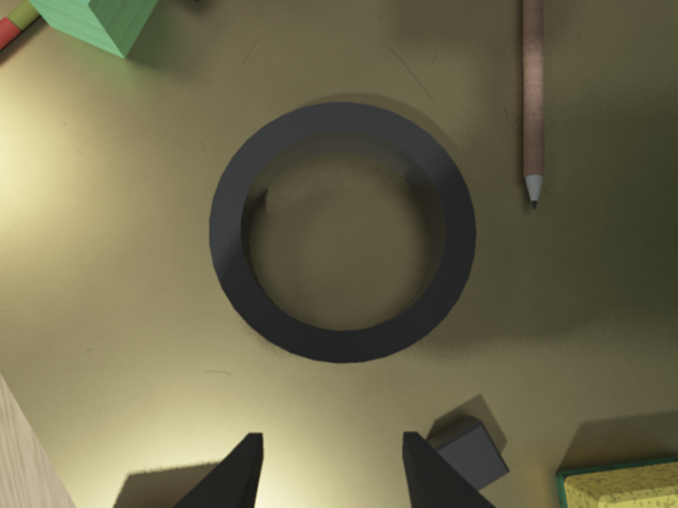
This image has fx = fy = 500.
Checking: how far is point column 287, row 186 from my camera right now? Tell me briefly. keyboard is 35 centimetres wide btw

Looks like 21.2 centimetres.

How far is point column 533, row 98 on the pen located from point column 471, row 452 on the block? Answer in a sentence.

I get 14.7 centimetres.

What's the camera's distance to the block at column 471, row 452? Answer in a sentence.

It's 18.2 centimetres away.

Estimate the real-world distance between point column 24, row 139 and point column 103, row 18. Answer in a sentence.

I get 6.2 centimetres.

